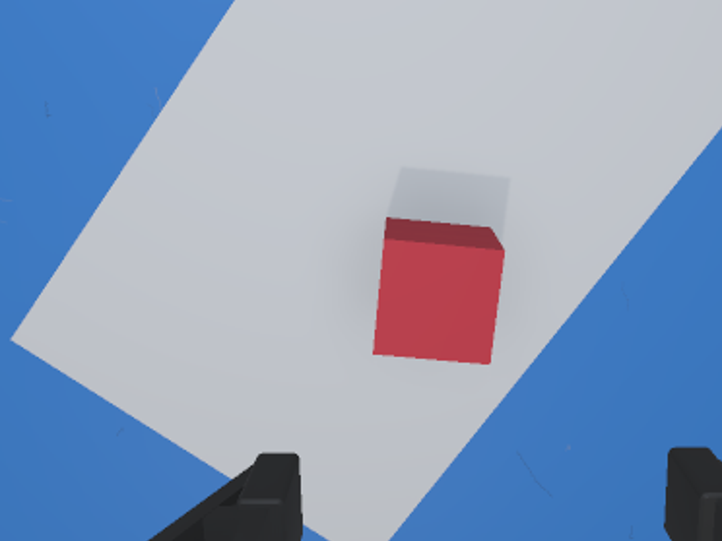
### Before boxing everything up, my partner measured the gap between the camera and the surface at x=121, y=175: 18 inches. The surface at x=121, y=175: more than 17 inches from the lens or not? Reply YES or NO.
YES

